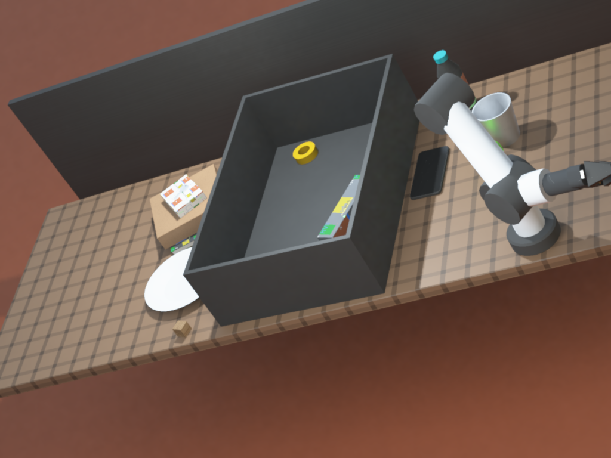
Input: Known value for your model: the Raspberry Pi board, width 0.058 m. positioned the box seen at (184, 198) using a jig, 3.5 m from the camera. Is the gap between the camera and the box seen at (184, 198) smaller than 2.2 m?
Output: No.
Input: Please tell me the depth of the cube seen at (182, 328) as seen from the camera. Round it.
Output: About 3.2 m.
